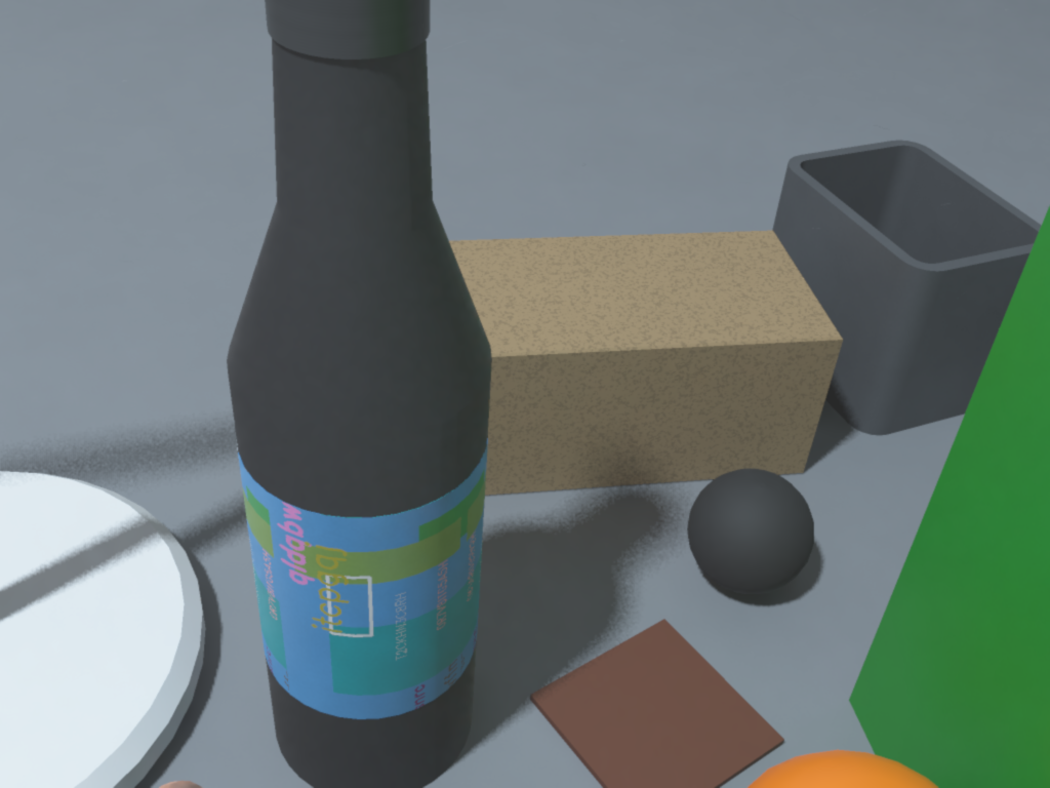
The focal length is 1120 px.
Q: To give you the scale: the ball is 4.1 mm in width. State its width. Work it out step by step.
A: 4.1 mm can't be right, so I'll go by the picture.
Depth ≈ 37.3 cm
Edges: (687, 530), (813, 530)
Size in pixels = 813 − 687 = 126 px
Actual size = depth × size in pixels ÷ focal length = 37.3 × 126 ÷ 1120 = 4.2 cm
